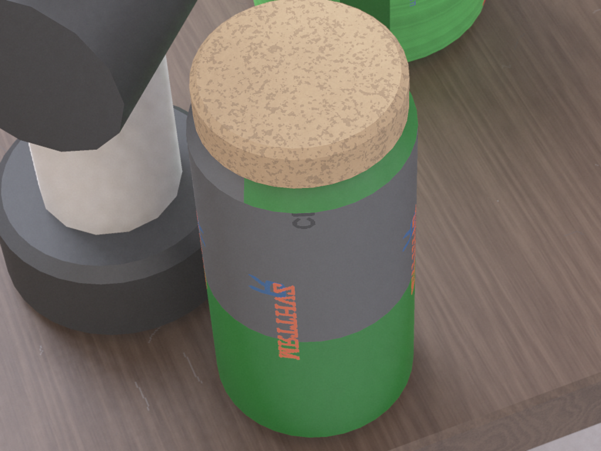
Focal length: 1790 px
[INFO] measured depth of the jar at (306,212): 45.2 cm
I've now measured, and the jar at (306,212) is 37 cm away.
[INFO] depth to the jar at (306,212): 37 cm
